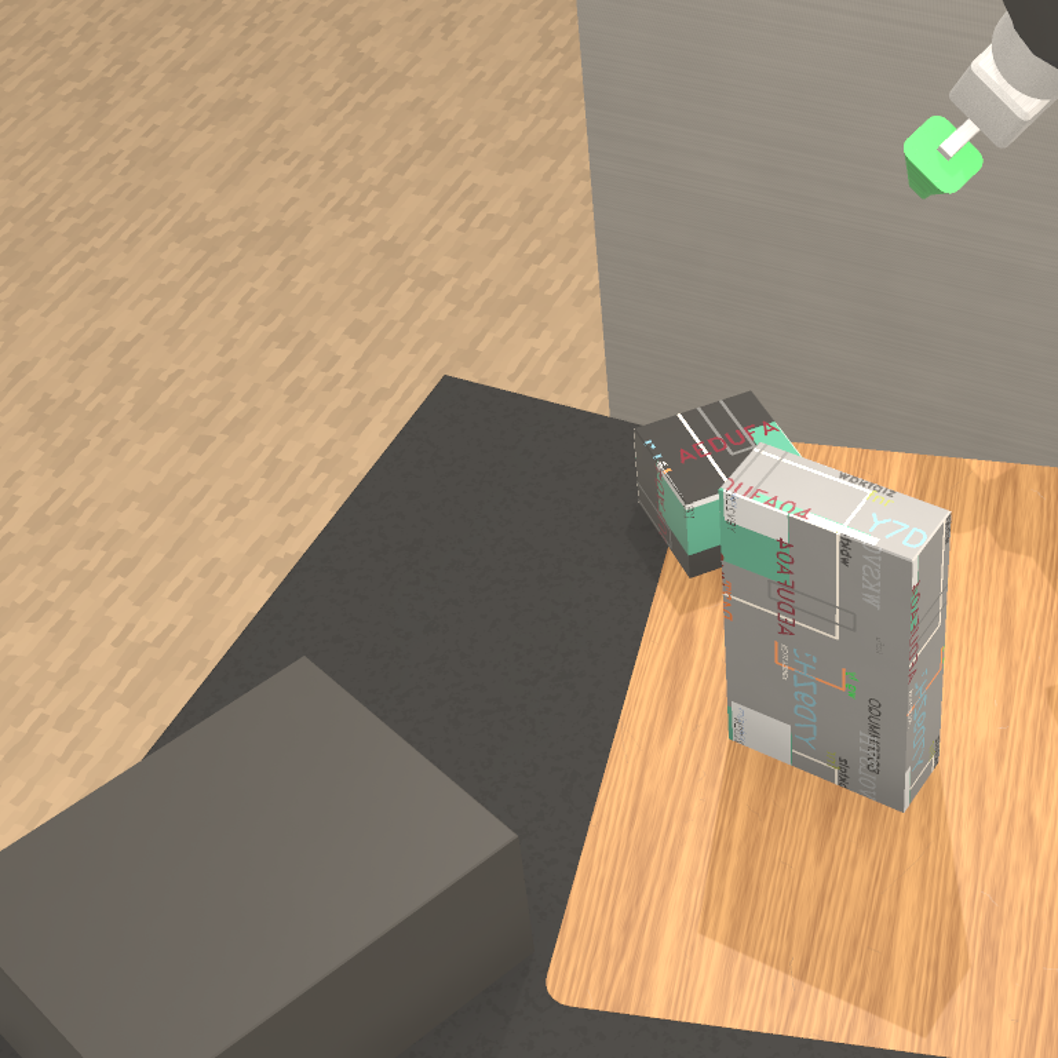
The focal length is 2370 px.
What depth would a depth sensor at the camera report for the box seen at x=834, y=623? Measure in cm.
106.2cm
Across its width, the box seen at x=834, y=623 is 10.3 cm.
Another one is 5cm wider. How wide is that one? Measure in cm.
15.3cm
